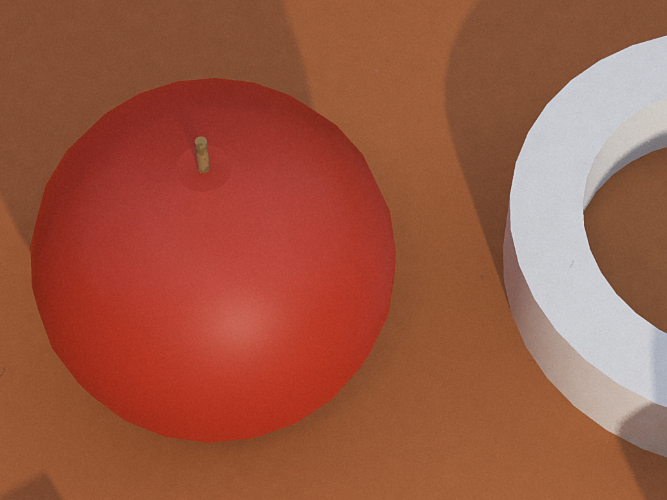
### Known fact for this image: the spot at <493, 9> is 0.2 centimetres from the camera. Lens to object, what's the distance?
I think there's been a mix-up: it looks like 53.9 centimetres, not 0.2 centimetres.

